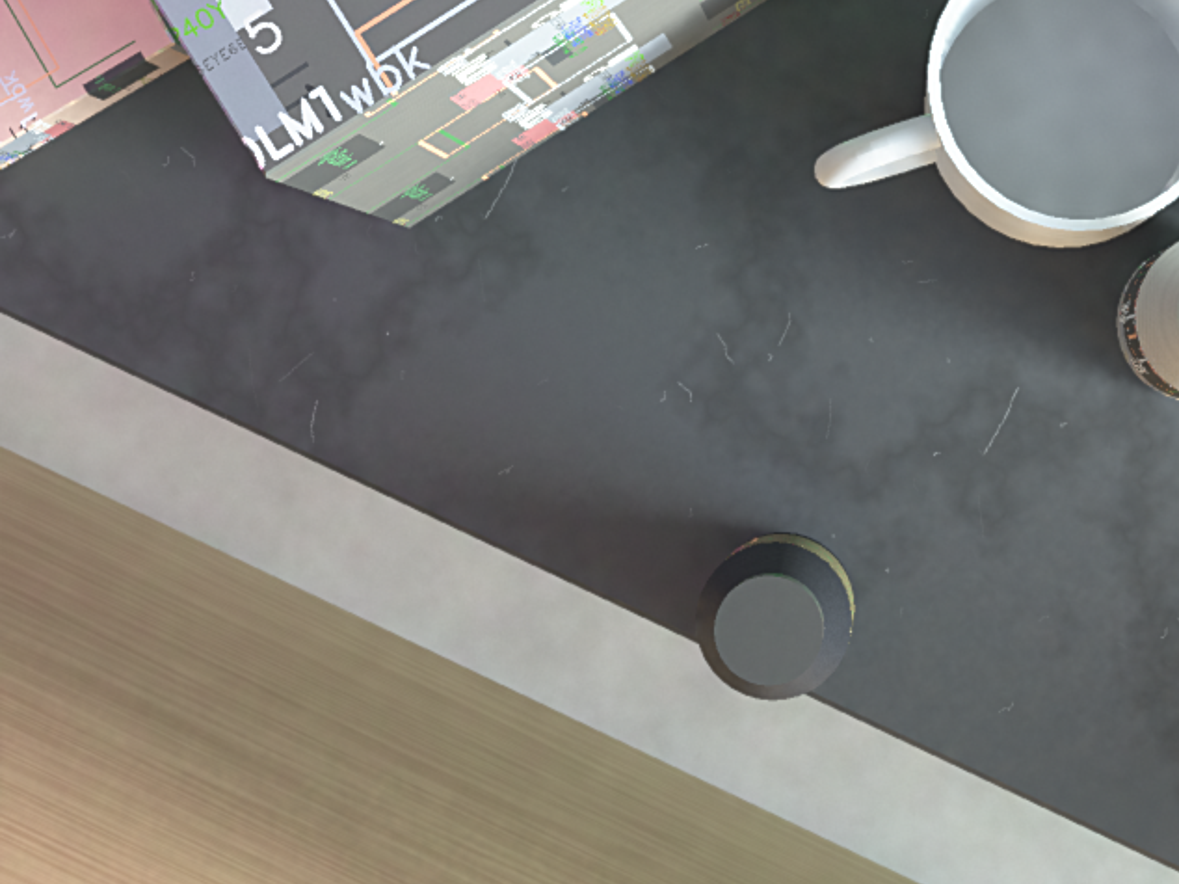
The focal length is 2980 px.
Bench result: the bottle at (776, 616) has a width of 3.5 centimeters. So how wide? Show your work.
True size = 3.5 cm (your figure)
Answer: 3.5 cm
